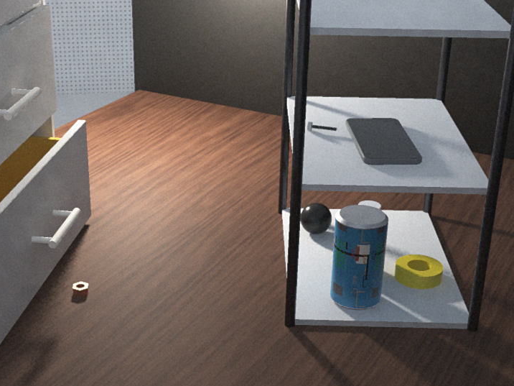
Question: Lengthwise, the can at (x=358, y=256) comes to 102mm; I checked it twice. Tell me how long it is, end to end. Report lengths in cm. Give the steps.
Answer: Real size = 10.2 cm (as stated)
So the length is 10.2 cm.
